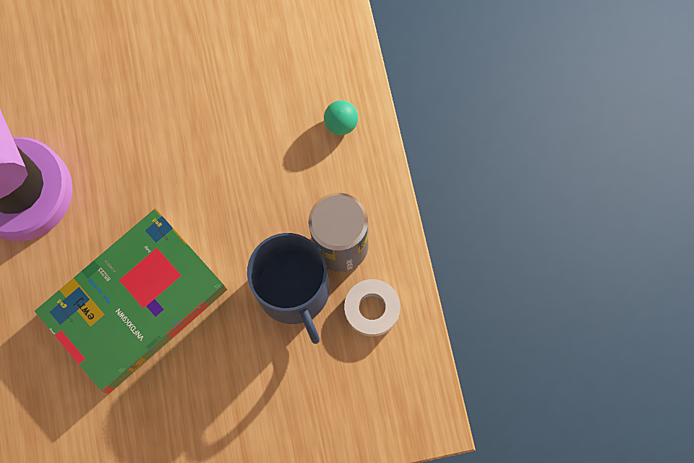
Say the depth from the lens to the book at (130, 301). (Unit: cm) 118 cm
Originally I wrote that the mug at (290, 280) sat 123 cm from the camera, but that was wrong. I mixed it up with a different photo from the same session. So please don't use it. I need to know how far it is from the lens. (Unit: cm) 121.1 cm
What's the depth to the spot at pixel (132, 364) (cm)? 116.3 cm
